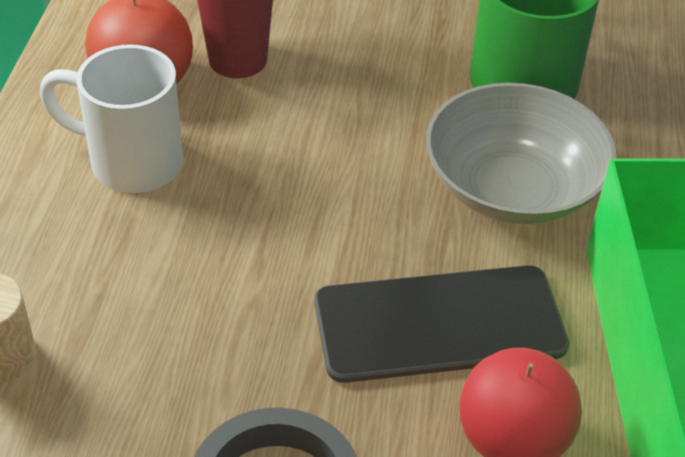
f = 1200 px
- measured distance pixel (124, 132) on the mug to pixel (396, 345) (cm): 23.7
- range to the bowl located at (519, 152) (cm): 90.1
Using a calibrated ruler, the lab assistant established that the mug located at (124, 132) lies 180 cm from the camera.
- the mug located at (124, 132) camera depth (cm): 180
